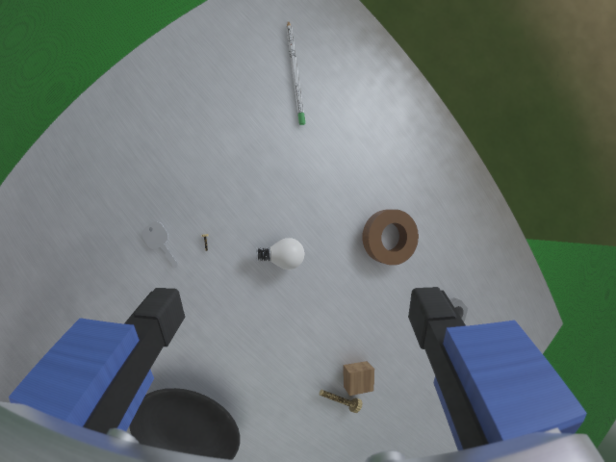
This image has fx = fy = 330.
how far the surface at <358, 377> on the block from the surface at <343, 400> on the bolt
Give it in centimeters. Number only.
4
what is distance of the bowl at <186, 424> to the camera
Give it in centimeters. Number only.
32
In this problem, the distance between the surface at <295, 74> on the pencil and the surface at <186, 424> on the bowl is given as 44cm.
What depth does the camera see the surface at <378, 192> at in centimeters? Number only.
37.9
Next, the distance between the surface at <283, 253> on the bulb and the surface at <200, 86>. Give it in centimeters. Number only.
20.9
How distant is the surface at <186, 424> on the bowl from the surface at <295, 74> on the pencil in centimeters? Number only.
44
